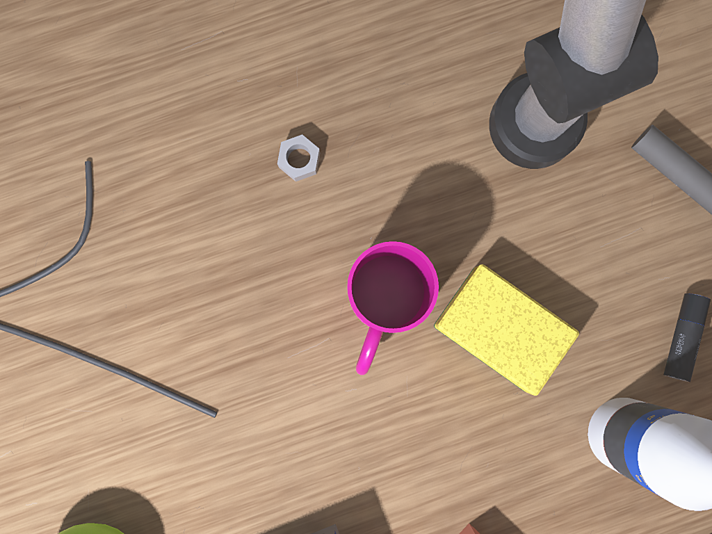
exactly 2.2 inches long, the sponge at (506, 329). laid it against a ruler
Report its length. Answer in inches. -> 2.2 inches
